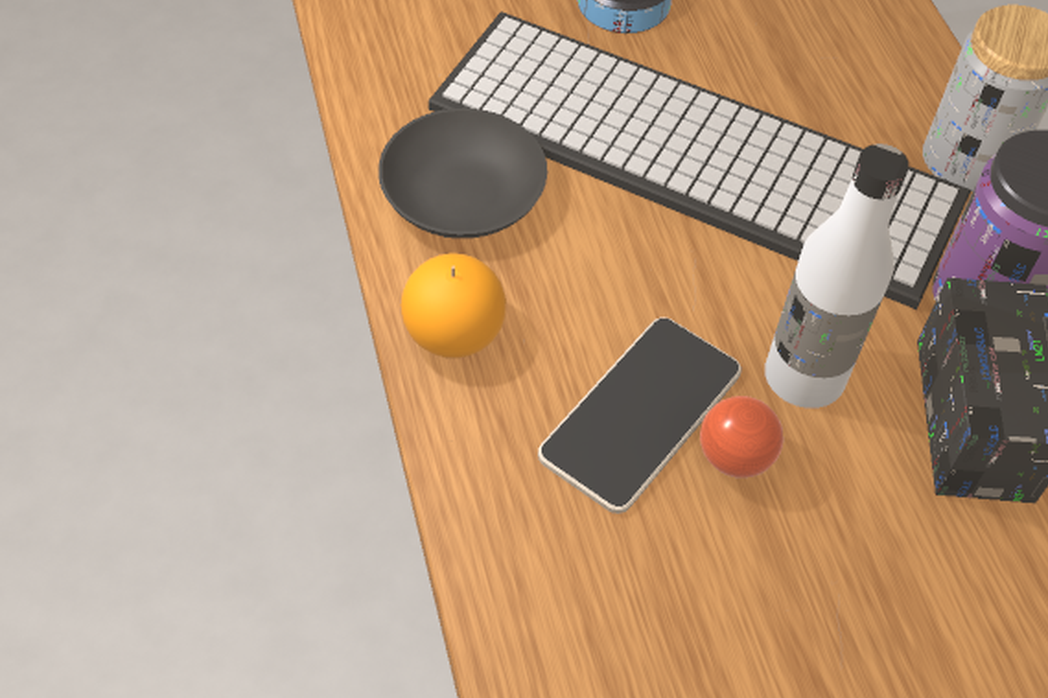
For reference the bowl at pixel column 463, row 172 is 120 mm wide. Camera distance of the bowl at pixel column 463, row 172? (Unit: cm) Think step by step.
Real size ≈ 12.0 cm (as stated)
Opposite edges: (378, 174), (546, 174)
Size in the image = 546 − 378 = 168 px
Focal length ≈ 1350 px
Depth = focal length × real size / size in the image = 1350 × 12.0 / 168 = 96.4 cm
